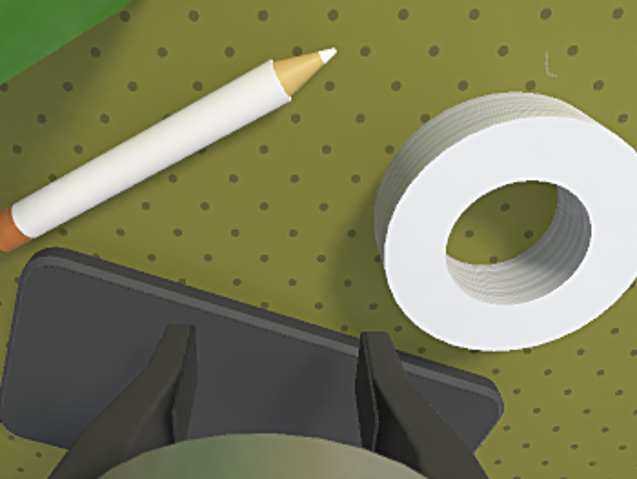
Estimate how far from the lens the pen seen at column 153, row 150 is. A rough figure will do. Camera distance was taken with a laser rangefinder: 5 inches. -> That's given as 5 inches.
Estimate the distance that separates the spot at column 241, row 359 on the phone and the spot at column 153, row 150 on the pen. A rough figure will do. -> 2 inches
